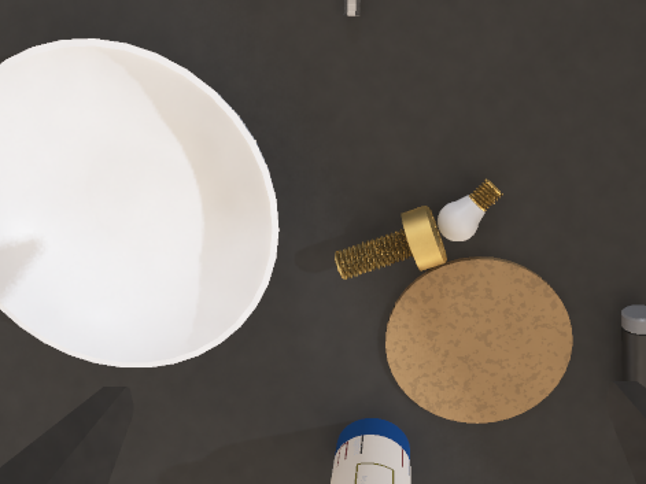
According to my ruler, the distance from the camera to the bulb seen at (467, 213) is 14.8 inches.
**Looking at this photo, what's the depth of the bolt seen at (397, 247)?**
15.2 inches from the camera.

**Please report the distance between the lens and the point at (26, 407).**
20.1 inches from the camera.

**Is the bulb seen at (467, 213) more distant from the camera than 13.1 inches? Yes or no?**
yes

